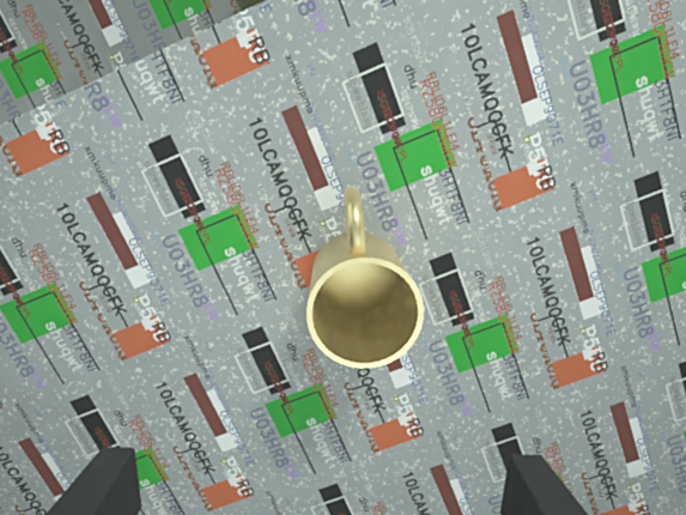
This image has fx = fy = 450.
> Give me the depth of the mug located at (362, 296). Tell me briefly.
Along the camera's viewing axis, the mug located at (362, 296) is 346 mm out.
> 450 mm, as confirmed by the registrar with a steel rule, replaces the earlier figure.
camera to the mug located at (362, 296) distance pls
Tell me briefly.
The depth of the mug located at (362, 296) is 450 mm.
